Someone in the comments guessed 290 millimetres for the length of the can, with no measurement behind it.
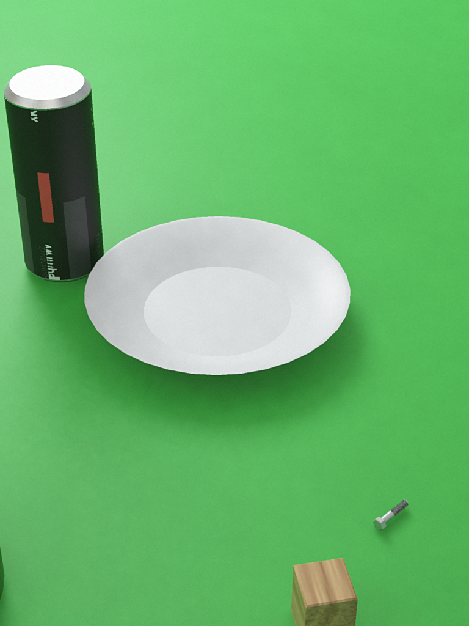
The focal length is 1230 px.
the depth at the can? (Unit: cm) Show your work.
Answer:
Actual size: about 13.9 cm
Edge pixels: (44, 66), (71, 281)
Size in pixels = sqrt((71 - 44)^2 + (281 - 66)^2) = 217 px
Distance = focal length * actual size / size in pixels = 1230 * 13.9 / 217 = 78.8 cm
